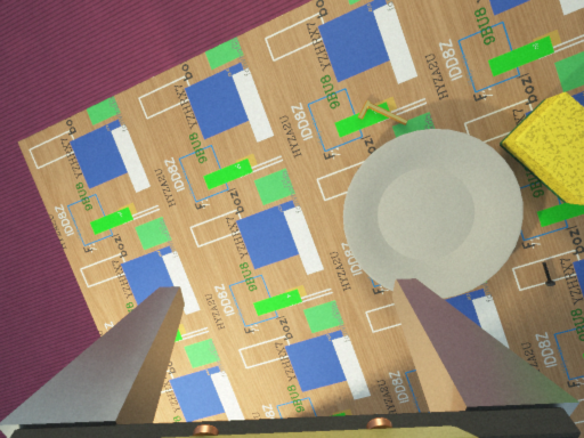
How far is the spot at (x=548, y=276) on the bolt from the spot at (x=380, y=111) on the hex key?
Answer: 27.9 centimetres
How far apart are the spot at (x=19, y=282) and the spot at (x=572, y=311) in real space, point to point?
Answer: 188.5 centimetres
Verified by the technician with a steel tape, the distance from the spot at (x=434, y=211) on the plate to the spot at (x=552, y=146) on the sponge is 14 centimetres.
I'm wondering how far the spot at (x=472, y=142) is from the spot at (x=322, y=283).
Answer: 25.9 centimetres
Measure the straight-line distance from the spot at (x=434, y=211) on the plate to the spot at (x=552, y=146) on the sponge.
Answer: 14 centimetres
